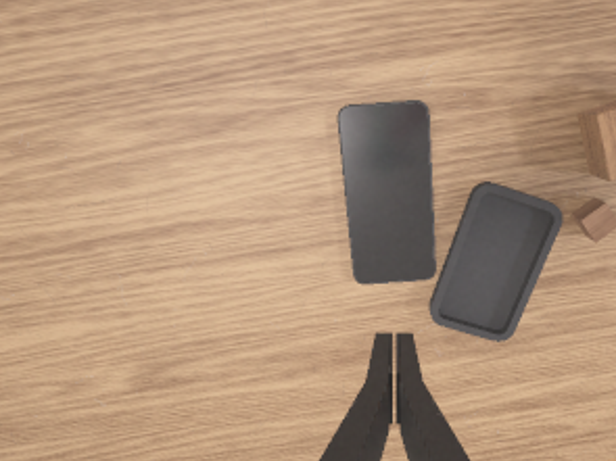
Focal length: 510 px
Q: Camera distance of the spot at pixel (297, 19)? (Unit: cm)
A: 42.2
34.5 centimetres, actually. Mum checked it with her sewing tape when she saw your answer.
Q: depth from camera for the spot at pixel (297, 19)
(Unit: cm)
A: 34.5
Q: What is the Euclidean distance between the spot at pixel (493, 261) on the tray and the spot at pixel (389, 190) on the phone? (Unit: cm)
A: 9.5
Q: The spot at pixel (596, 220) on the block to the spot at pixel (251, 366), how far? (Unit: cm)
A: 28.3
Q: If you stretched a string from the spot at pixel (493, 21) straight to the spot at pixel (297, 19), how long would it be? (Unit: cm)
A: 12.7
